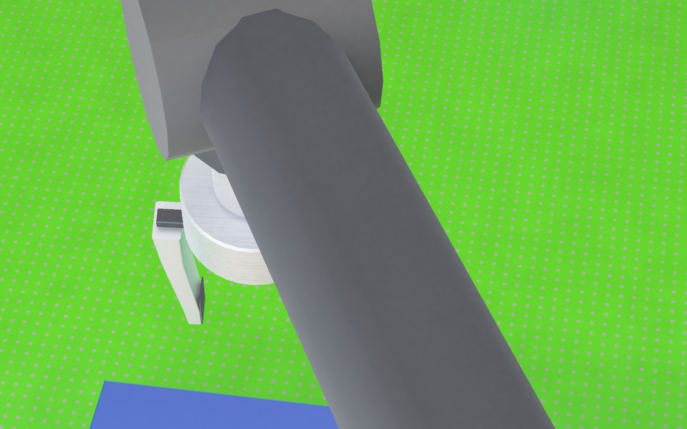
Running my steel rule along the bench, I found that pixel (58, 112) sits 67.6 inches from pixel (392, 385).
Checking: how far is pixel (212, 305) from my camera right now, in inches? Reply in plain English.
80.5 inches.
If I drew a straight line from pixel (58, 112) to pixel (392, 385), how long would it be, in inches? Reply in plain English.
It comes to 67.6 inches.
